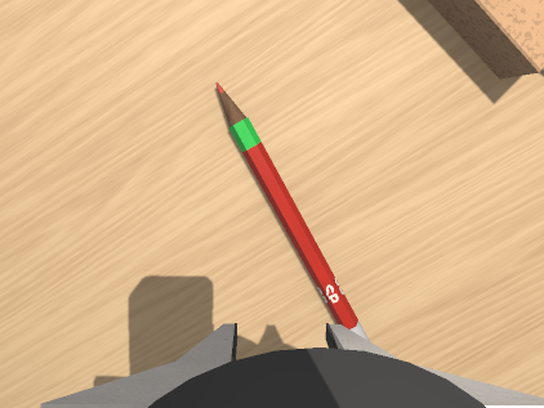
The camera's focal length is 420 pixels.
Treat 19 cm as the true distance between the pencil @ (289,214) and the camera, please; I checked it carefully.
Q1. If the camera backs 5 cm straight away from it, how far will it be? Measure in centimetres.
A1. 24 cm.

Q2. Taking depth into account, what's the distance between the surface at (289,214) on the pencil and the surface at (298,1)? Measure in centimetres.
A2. 9.2 cm.

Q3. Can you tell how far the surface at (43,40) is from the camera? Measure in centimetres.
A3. 17.8 cm.

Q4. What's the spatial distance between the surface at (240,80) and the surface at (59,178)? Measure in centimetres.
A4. 9.4 cm.

